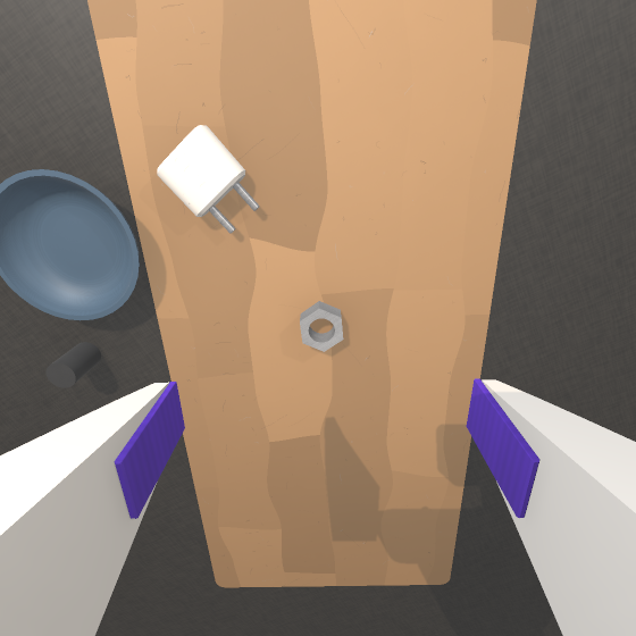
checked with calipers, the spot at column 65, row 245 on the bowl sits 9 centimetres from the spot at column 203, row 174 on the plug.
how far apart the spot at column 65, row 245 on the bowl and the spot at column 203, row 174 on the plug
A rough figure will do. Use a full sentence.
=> From the spot at column 65, row 245 on the bowl to the spot at column 203, row 174 on the plug it is 9 centimetres.
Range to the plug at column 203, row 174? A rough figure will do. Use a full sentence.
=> The distance from the camera to the plug at column 203, row 174 is 17 centimetres.
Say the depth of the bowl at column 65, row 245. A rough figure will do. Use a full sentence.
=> The z-distance from the camera to the bowl at column 65, row 245 is 20 centimetres.
